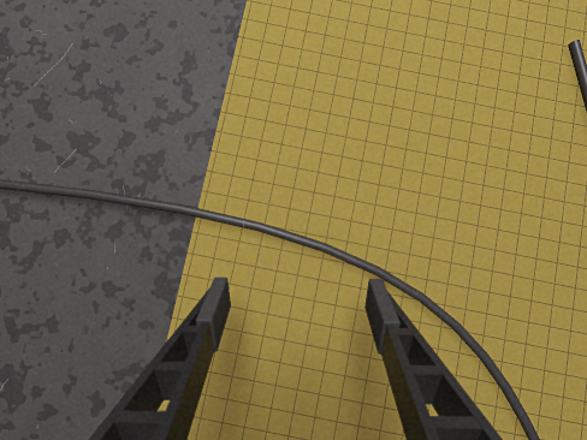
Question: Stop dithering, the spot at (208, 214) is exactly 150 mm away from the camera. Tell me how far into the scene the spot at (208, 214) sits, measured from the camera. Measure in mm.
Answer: 150 mm

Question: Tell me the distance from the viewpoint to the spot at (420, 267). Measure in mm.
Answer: 155 mm

